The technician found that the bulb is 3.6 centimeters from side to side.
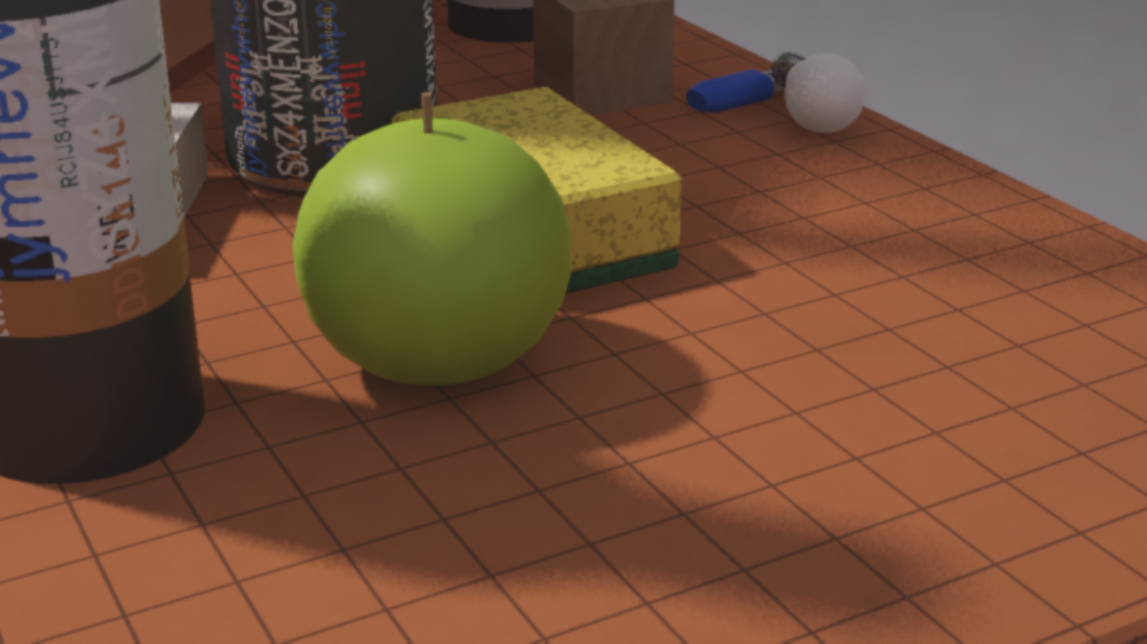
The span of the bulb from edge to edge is 3.6 centimeters.
